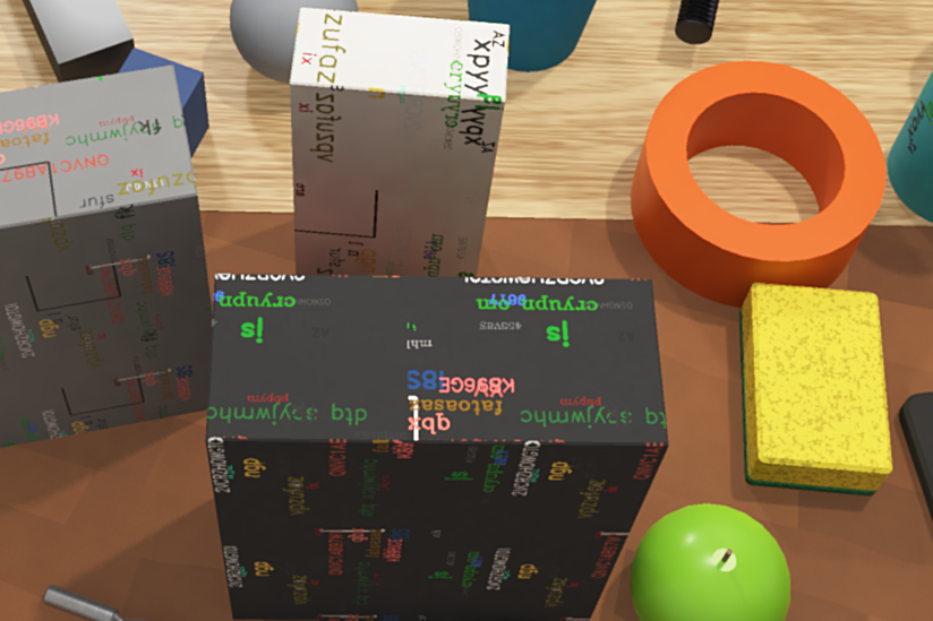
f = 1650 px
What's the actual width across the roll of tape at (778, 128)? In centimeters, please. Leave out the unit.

11.1

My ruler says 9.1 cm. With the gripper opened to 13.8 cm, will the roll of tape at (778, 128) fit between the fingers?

yep

